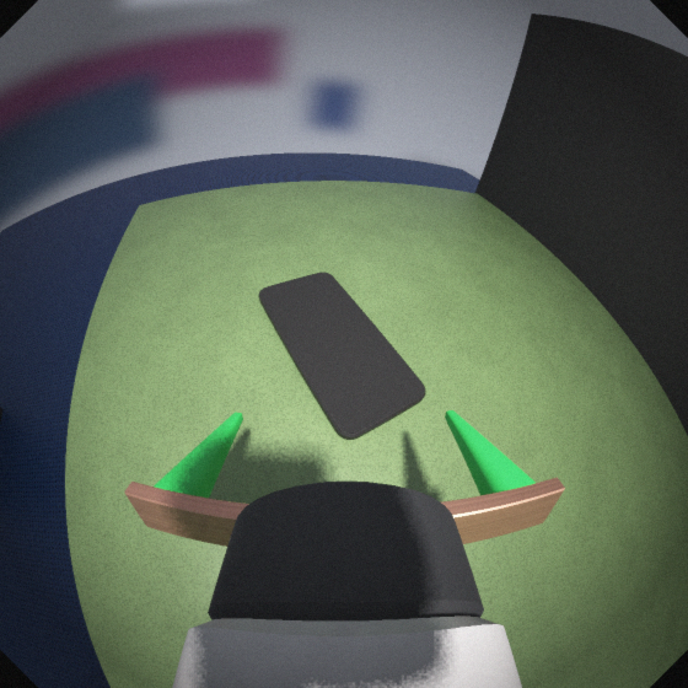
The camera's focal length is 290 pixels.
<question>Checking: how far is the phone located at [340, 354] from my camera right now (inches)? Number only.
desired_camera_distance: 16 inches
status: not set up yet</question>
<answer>8.3</answer>
